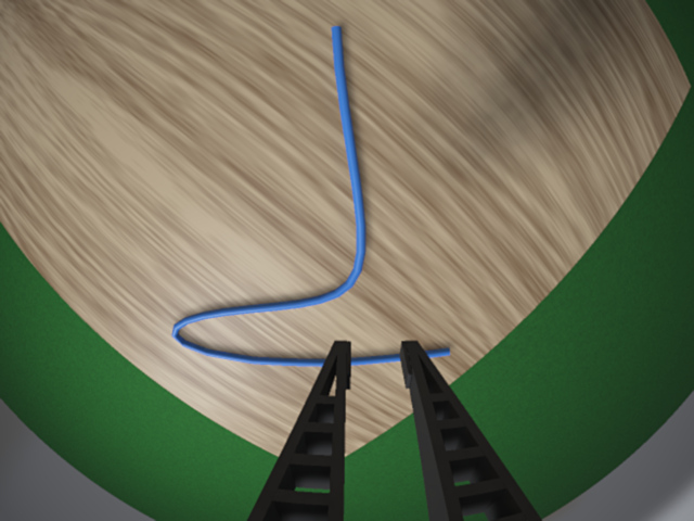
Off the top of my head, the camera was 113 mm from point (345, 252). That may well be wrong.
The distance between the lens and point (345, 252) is 180 mm.
